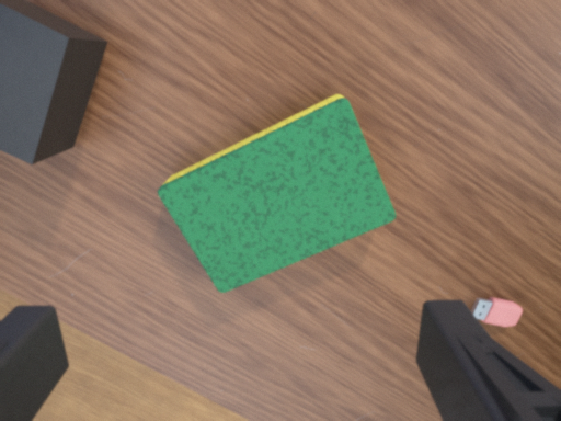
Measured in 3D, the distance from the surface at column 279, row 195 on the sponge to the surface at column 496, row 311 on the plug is 169 mm.
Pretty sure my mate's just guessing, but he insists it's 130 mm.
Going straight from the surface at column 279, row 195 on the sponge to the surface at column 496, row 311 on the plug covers 169 mm.
